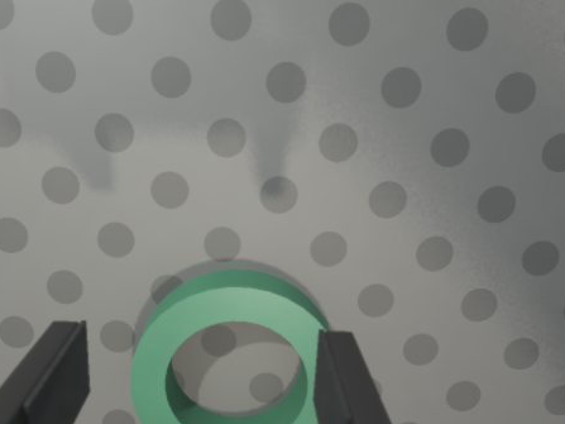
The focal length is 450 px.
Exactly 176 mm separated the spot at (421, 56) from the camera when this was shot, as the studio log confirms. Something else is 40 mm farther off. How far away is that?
216 mm
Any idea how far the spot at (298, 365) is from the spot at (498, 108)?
136 mm
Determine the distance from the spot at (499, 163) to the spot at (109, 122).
158 mm
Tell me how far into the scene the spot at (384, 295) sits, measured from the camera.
201 mm
